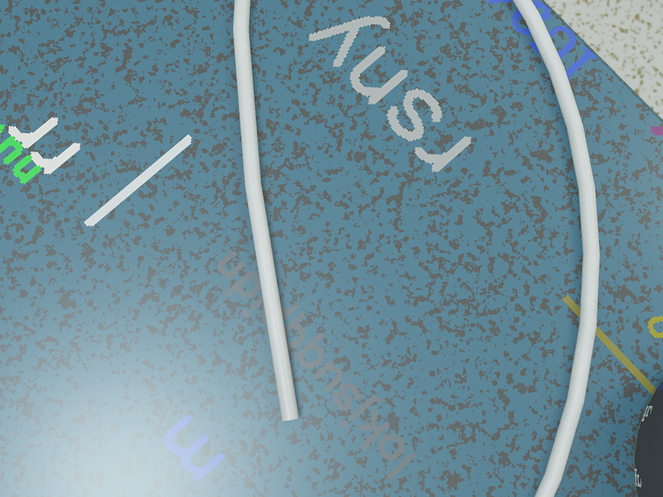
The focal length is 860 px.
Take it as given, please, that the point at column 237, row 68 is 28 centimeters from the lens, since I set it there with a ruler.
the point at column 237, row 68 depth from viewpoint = 28 centimeters.
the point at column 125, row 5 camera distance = 29 centimeters.
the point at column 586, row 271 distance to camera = 27 centimeters.
